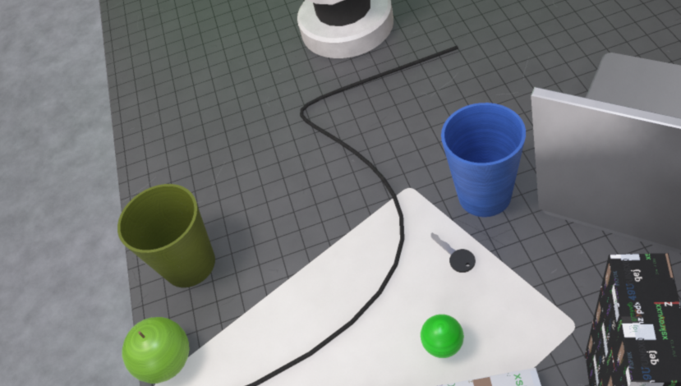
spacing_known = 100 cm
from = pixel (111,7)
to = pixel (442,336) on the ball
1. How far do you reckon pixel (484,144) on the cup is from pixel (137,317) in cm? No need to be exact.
53
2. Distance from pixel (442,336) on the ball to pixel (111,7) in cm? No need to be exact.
100
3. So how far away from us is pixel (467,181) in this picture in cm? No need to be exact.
87
